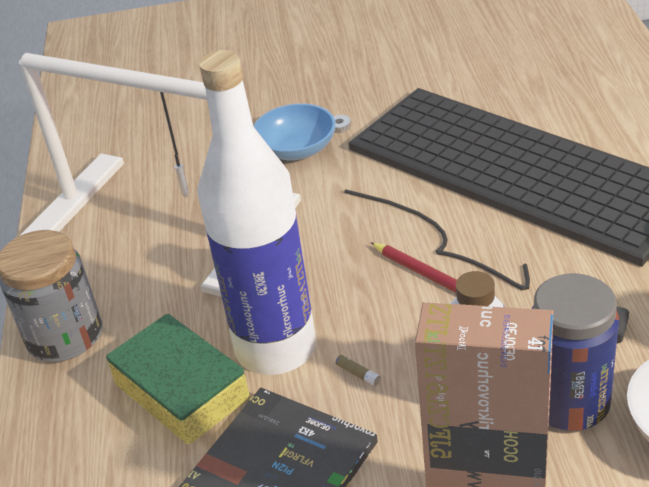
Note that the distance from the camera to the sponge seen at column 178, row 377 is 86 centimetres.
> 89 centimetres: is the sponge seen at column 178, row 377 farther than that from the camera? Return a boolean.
False
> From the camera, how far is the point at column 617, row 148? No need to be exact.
109 centimetres
